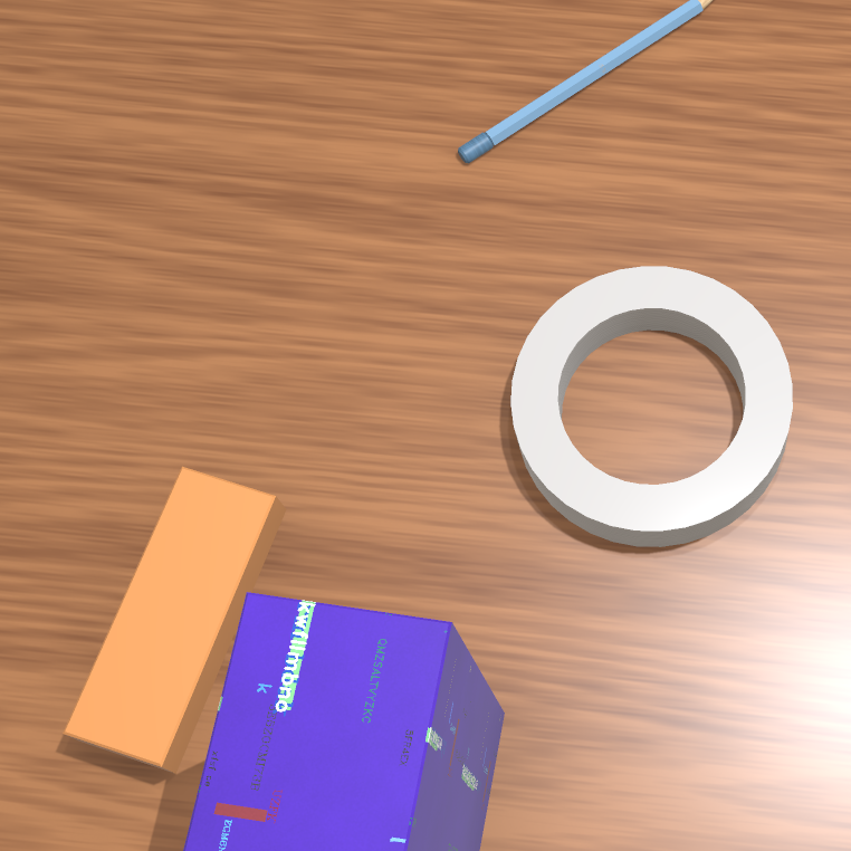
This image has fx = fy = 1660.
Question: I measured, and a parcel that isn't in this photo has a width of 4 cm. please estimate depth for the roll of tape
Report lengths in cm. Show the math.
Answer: True size: about 11.3 cm
Opposite edges: (513, 381), (788, 431)
Size in pixels = sqrt((788 - 513)^2 + (431 - 381)^2) = 280 px
Depth = focal length * true size / size in pixels = 1660 * 11.3 / 280 = 67.0 cm
